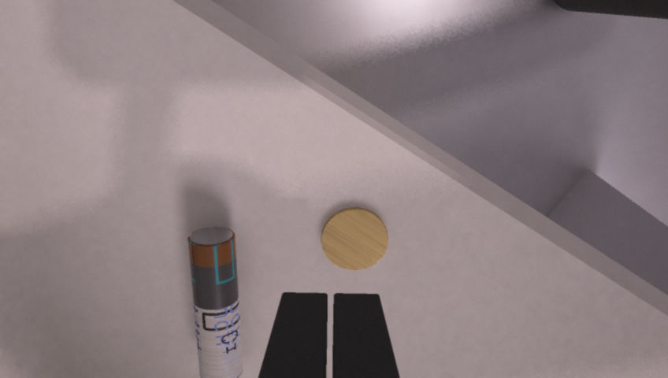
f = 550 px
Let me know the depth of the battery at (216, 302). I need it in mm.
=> Approximately 168 mm
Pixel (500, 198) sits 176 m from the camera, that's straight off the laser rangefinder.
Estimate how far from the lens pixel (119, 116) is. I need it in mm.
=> Approximately 163 mm
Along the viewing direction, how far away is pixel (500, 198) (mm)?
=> Roughly 176 mm. The 176 m figure must have the wrong number or unit.
